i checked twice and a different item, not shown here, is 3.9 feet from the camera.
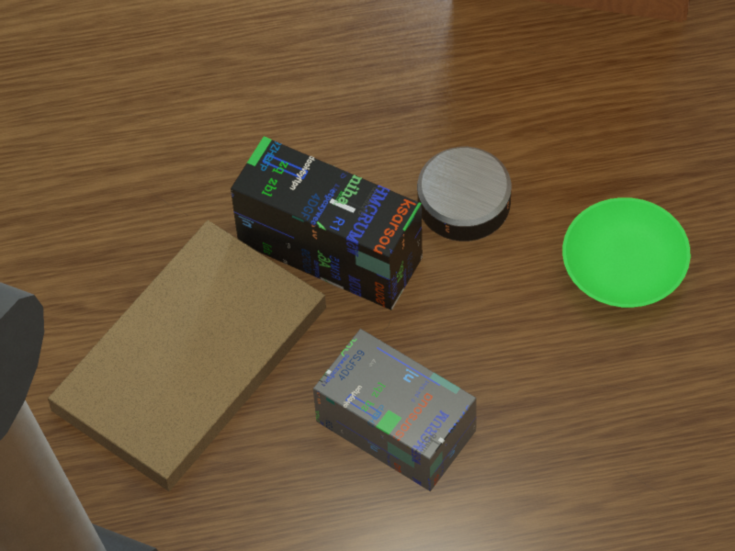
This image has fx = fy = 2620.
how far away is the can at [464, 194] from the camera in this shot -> I'd say 7.7 feet.
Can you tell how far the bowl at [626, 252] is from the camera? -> Looks like 7.7 feet.
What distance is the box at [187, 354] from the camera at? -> The box at [187, 354] sits about 7.5 feet away.
